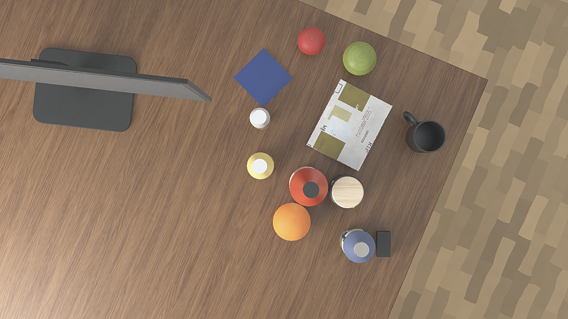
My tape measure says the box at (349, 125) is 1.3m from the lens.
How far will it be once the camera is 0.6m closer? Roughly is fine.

0.7m

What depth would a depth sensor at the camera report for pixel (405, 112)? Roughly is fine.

around 1.3m

